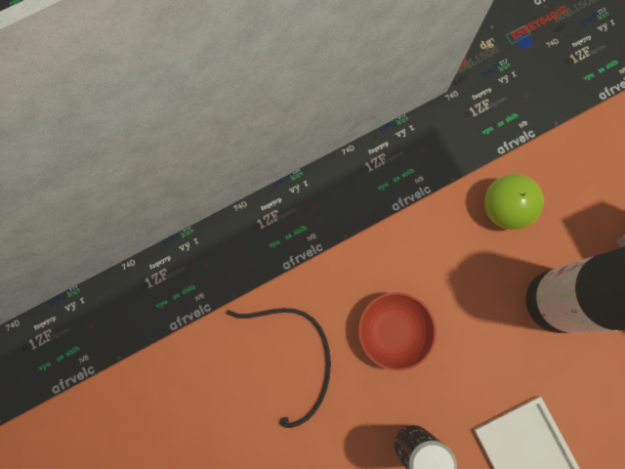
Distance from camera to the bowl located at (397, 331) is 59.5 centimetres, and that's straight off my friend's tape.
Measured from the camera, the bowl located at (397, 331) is 59.5 centimetres away.
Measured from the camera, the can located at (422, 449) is 47.8 centimetres away.
